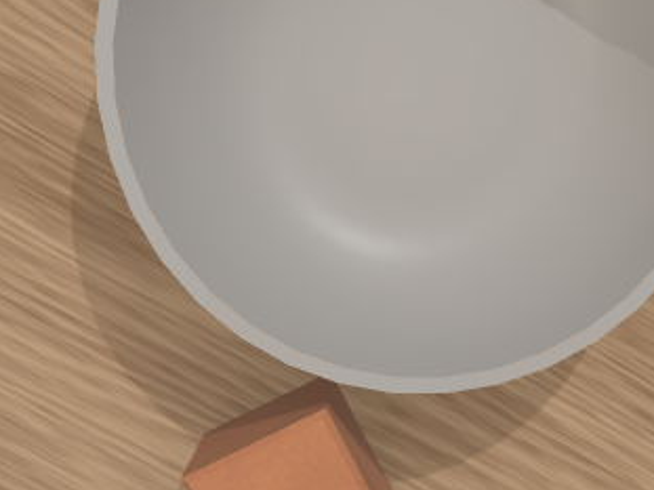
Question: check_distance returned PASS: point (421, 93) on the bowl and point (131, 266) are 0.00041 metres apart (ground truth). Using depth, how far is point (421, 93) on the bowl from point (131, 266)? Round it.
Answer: That 0.00041 metres doesn't fit this picture. I'd estimate 0.07 metres.

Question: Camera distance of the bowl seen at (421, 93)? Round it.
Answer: 0.2 metres.

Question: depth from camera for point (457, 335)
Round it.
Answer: 0.19 metres.

